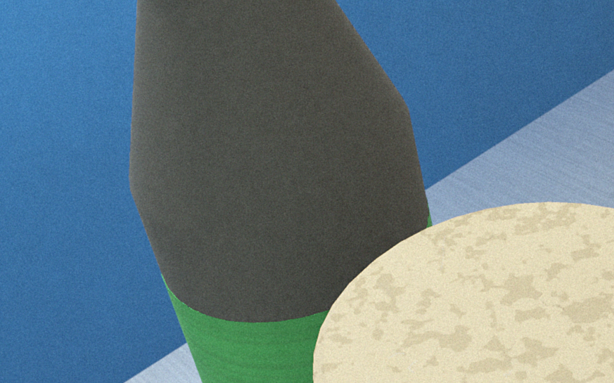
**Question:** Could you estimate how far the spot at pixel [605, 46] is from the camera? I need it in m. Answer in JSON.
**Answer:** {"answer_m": 0.716}

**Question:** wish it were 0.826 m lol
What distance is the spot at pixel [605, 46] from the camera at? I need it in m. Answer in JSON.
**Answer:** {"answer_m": 0.716}

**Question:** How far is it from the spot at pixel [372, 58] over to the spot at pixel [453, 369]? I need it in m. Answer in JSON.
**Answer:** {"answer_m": 0.088}

